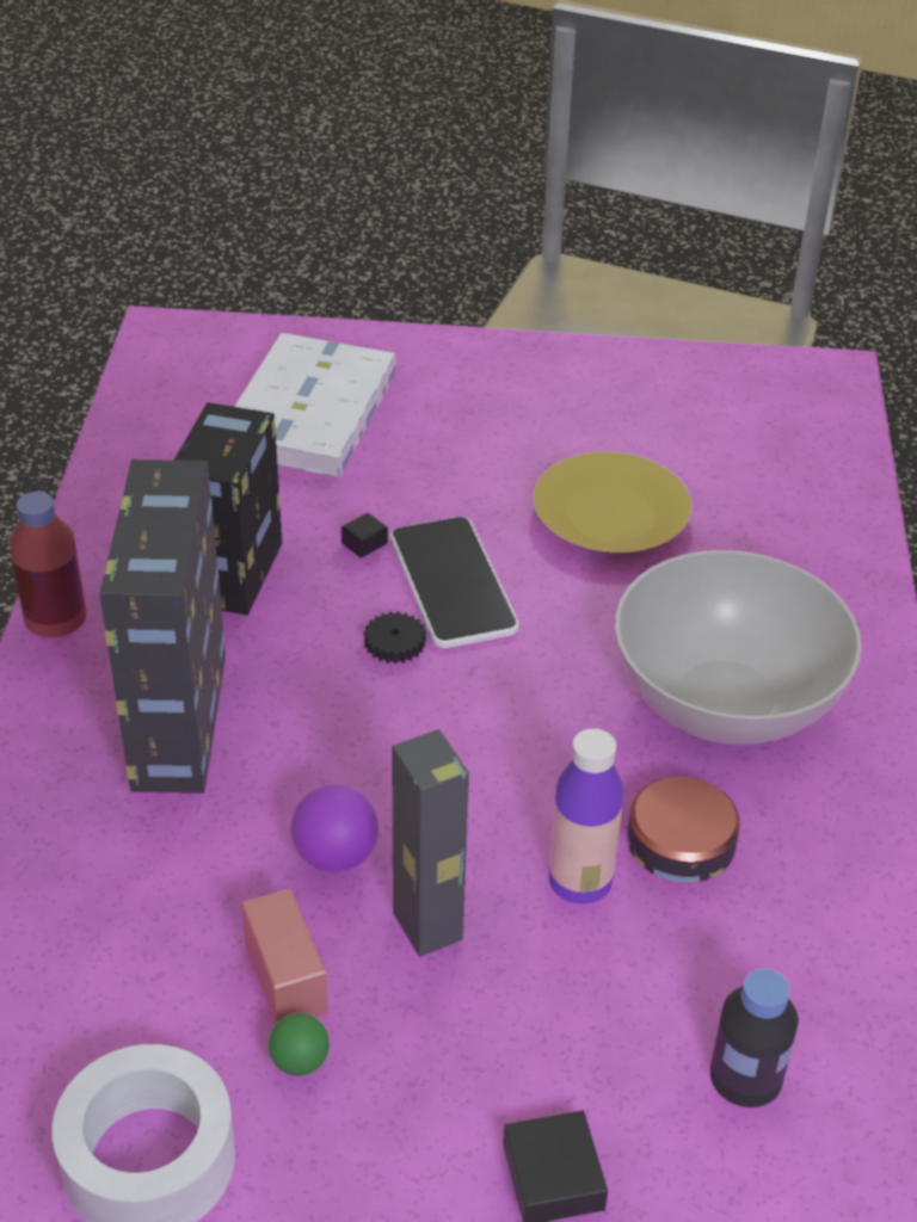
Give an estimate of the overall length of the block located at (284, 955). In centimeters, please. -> ~8.7 cm
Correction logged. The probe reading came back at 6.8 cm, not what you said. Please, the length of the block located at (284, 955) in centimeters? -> 6.8 cm
